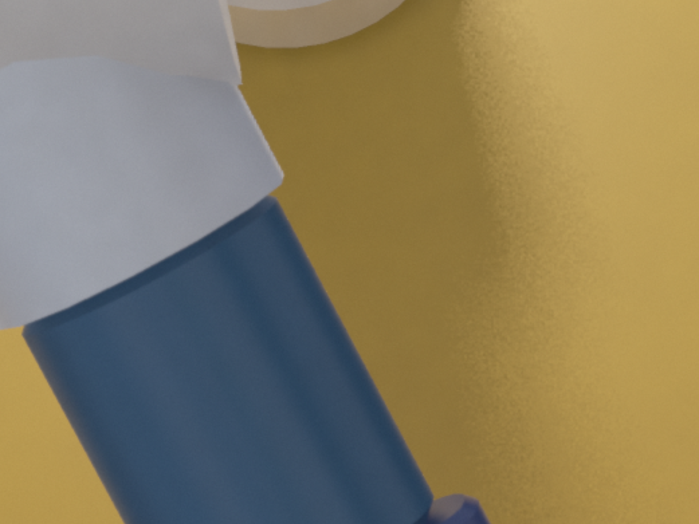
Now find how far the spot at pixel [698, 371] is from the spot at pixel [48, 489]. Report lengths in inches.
8.1 in.
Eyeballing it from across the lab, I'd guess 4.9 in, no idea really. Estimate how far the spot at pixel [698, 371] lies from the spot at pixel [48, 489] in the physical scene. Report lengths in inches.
8.1 in.
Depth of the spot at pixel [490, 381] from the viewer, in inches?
48.7 in.
